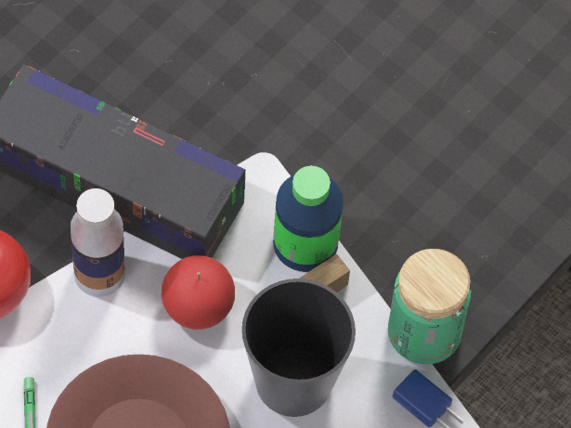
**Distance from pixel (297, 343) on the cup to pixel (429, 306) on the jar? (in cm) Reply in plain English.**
Looks like 14 cm.

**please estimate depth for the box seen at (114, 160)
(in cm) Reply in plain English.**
Estimated at 233 cm.

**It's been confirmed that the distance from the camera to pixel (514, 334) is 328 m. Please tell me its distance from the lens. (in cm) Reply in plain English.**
I think there's been a mix-up: it looks like 328 cm, not 328 m.

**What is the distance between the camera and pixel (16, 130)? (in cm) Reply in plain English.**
The depth is 234 cm.

